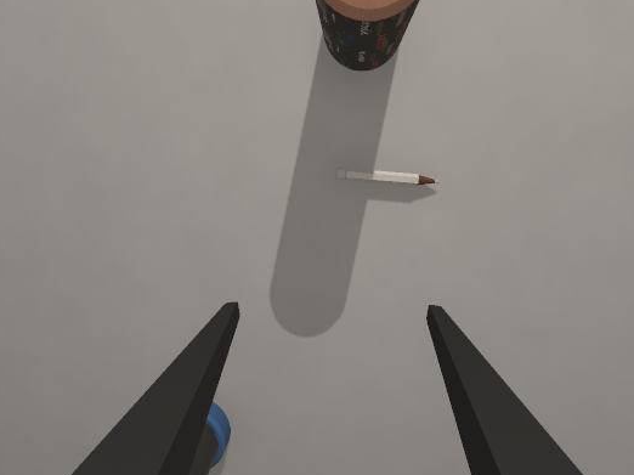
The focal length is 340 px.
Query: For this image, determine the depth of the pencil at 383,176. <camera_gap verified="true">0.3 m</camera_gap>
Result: 0.3 m
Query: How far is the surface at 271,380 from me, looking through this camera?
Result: 0.375 m
